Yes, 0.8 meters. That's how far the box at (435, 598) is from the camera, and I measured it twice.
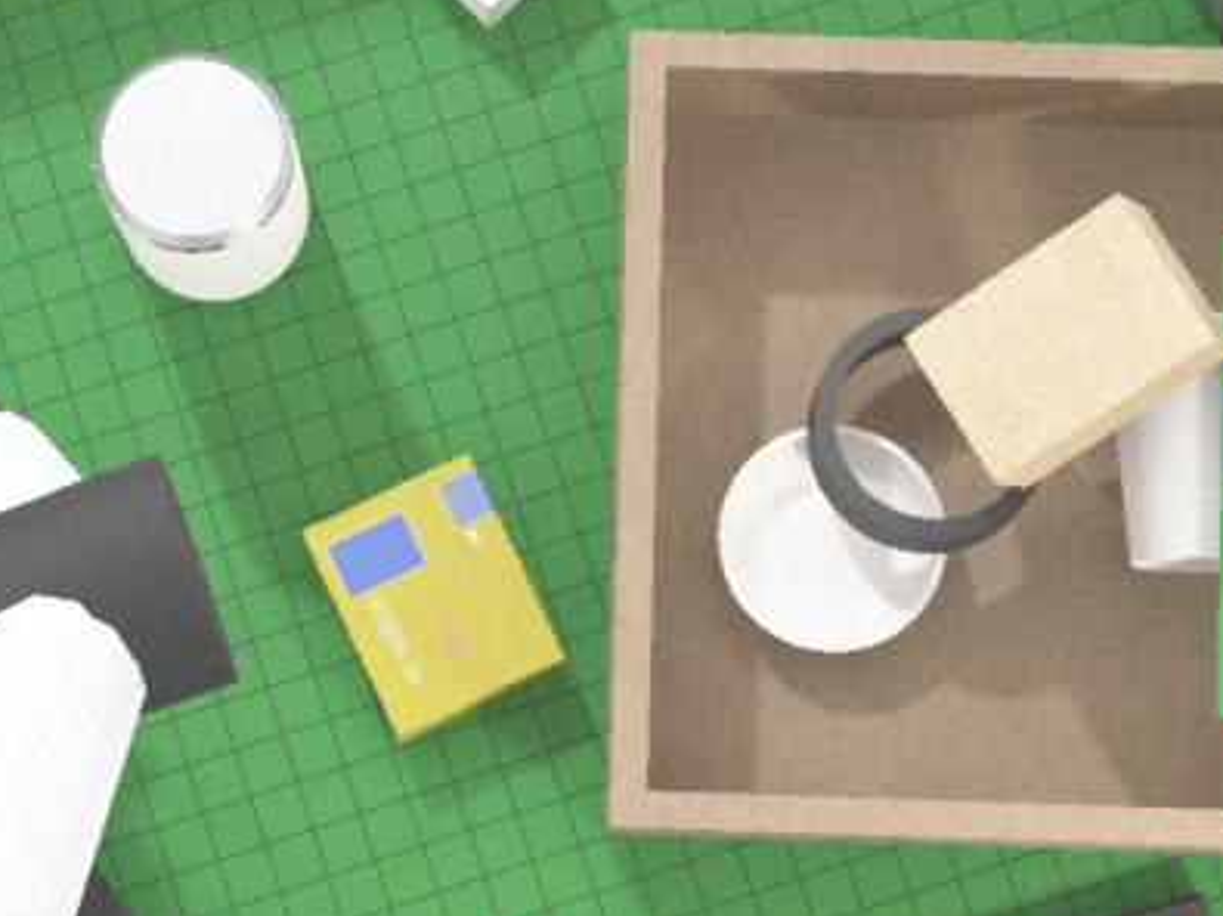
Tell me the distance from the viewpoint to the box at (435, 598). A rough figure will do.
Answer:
0.8 meters
